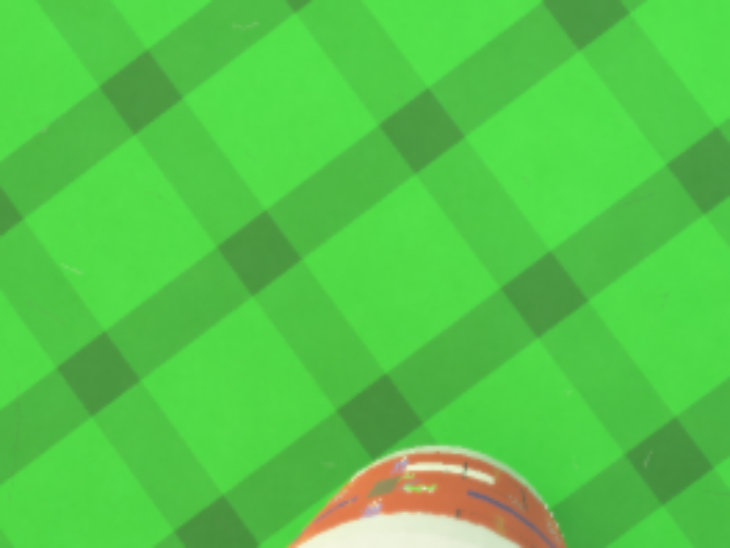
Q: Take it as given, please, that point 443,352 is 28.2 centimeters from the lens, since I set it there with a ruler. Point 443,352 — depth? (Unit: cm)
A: 28.2 centimetres
